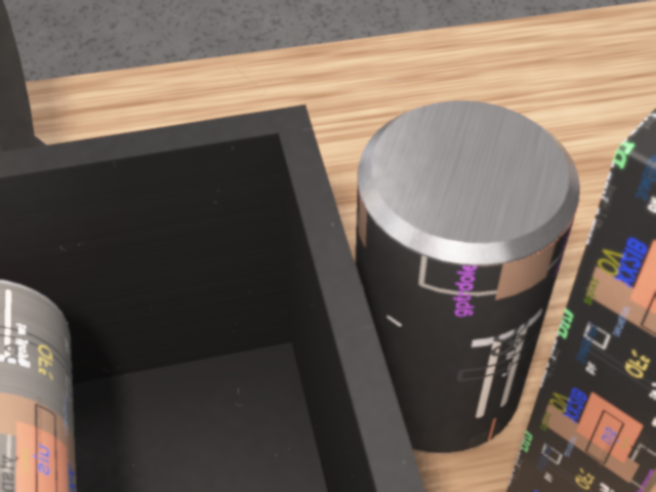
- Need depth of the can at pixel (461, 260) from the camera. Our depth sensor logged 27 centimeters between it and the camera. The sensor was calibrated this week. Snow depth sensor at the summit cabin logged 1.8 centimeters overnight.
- 27 centimeters.
